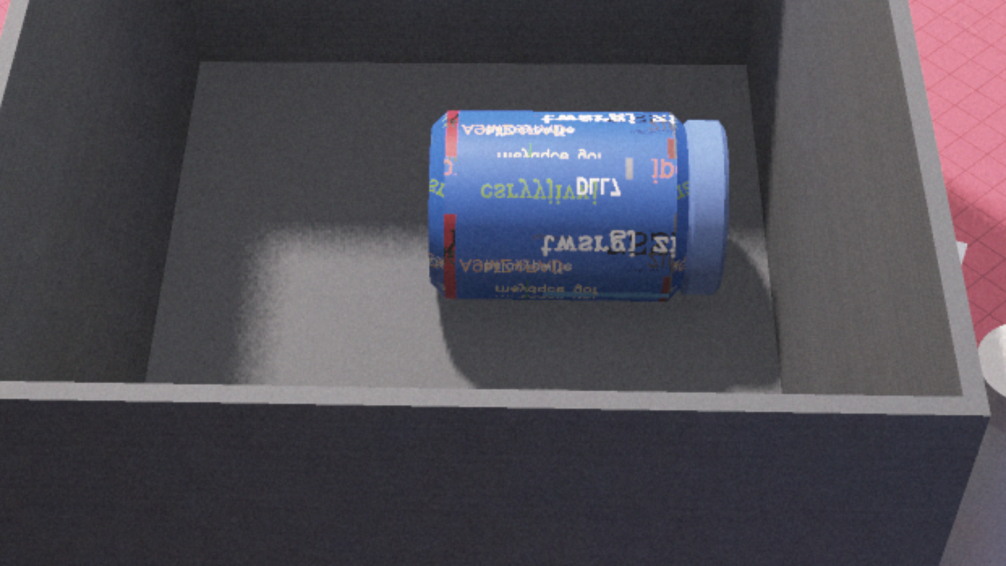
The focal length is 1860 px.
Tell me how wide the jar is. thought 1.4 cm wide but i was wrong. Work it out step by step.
Distance: about 71.7 cm
Edge pixels: (578, 299), (579, 112)
Span in pixels = sqrt((579 - 578)^2 + (299 - 112)^2) = 187 px
Real span = distance * span in pixels / focal length = 71.7 * 187 / 1860 = 7.2 cm
